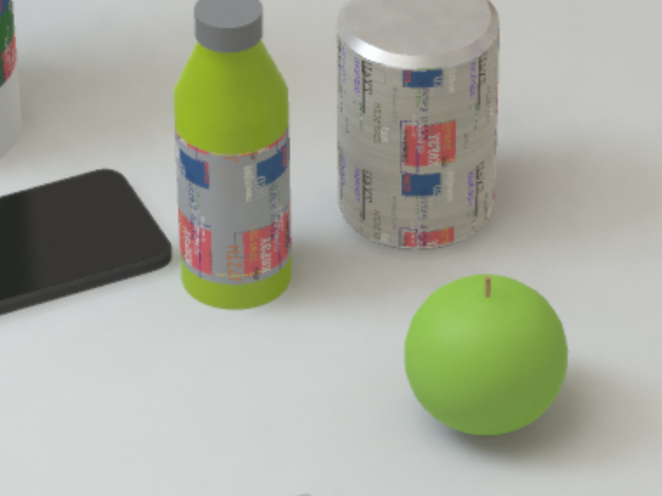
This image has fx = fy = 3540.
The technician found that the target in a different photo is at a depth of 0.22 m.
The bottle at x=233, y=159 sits 1.56 m from the camera.
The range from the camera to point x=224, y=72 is 1.54 m.
